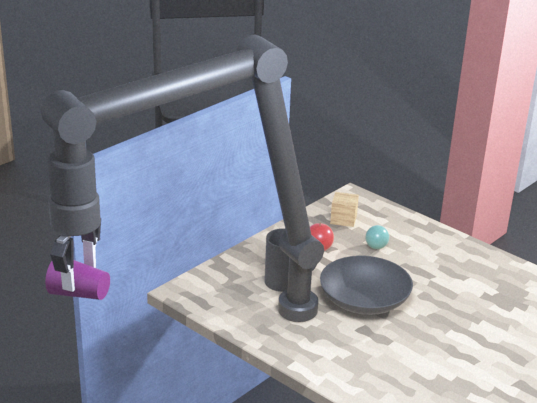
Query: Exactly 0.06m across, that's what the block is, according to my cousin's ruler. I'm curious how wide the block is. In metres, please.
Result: 0.06m
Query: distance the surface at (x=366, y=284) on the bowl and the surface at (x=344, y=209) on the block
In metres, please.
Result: 0.26m
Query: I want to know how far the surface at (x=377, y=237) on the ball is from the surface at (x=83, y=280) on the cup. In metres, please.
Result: It comes to 0.79m.
